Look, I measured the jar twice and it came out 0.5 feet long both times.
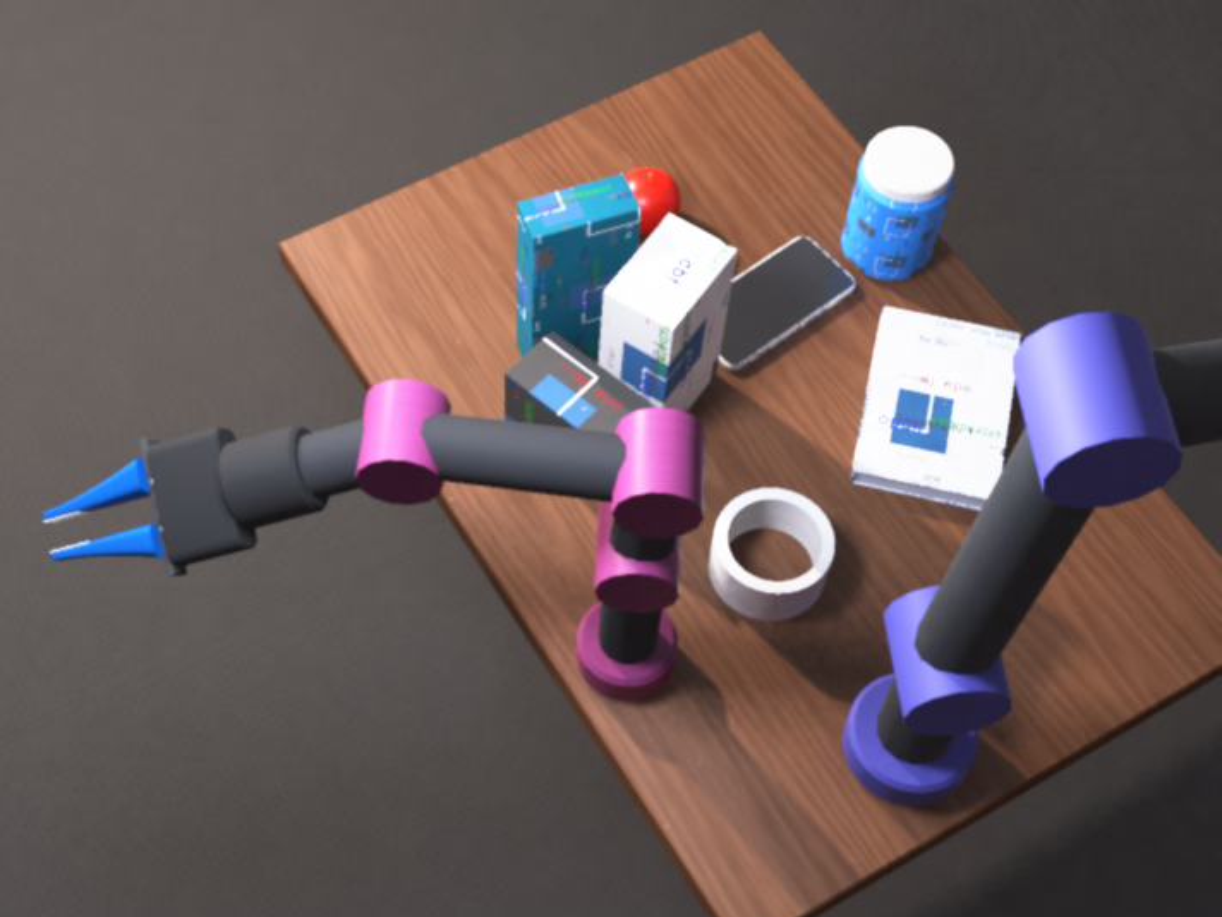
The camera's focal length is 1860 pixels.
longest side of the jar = 0.5 feet
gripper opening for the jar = 0.3 feet
